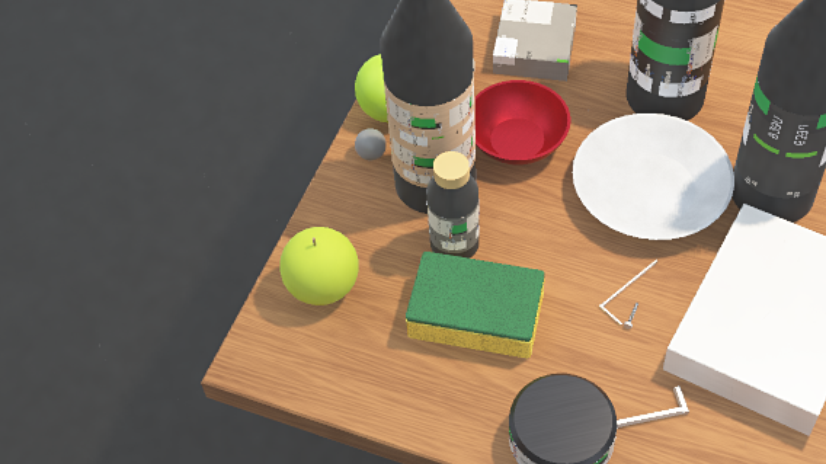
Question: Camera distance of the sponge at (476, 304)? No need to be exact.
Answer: About 105 centimeters

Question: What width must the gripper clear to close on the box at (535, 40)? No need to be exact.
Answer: About 7 centimeters

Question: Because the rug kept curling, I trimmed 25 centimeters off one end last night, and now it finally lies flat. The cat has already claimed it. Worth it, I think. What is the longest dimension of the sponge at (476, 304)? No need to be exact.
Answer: About 11 centimeters

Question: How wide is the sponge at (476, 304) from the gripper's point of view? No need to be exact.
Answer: About 8 centimeters

